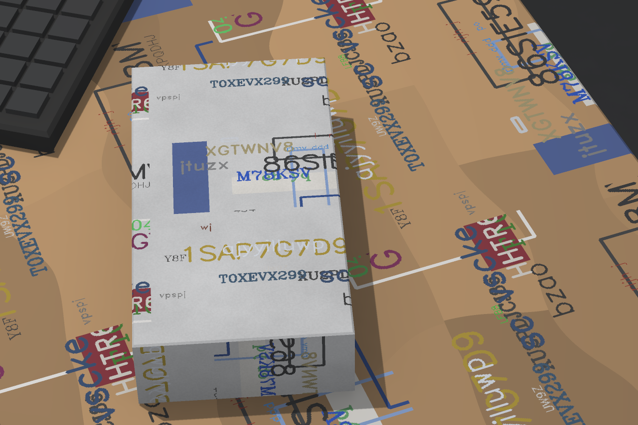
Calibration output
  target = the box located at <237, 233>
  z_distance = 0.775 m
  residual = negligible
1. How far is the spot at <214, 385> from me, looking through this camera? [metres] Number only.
0.753
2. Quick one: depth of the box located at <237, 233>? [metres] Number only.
0.775
